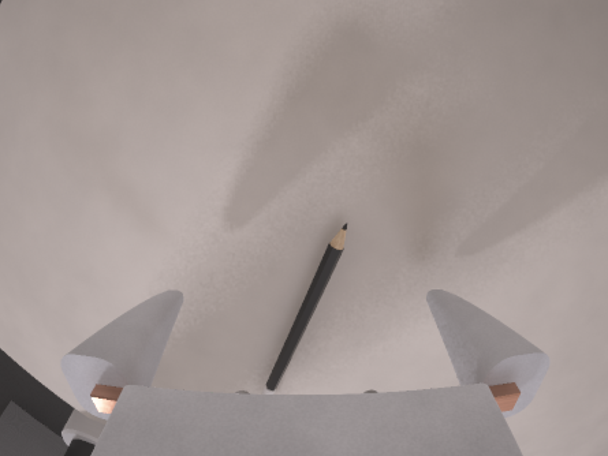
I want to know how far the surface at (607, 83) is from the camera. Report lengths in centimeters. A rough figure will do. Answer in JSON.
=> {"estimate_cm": 11}
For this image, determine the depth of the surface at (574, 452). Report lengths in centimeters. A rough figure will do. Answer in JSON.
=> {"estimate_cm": 25}
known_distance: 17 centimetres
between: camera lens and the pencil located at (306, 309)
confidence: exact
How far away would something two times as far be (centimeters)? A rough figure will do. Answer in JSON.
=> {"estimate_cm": 34}
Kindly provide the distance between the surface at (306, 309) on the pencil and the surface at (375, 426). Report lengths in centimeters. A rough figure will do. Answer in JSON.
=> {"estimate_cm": 10}
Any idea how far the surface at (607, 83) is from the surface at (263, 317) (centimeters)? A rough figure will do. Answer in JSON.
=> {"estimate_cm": 21}
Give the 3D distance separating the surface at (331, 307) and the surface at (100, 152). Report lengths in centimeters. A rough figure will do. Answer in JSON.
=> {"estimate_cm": 14}
